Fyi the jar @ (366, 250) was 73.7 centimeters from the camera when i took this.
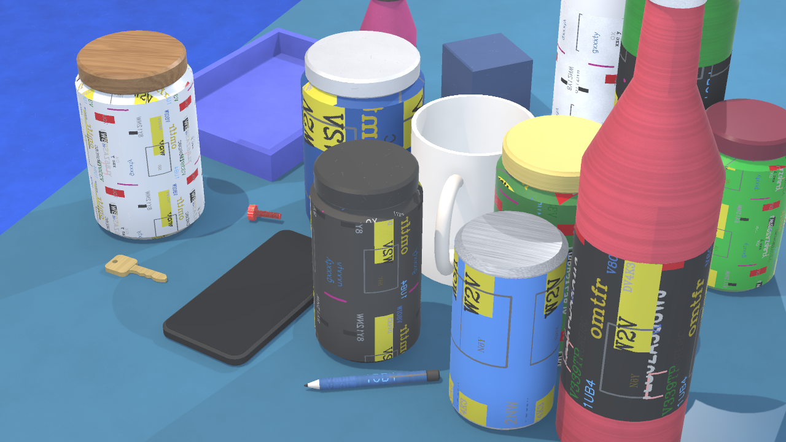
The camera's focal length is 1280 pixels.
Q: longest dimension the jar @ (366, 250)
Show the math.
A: Depth = 73.7 cm (given)
Edge pixels: (366, 139), (366, 362)
Apparent size = 362 - 139 = 223 px
True size = depth · apparent size / focal length = 73.7 · 223 / 1280 = 12.8 cm
